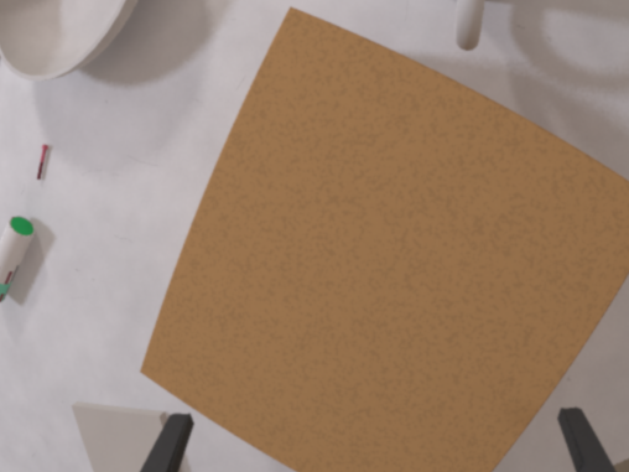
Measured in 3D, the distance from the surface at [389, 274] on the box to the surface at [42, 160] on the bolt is 25.8 centimeters.
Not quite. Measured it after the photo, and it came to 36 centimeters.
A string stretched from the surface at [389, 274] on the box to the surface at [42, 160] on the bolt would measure 36 centimeters.
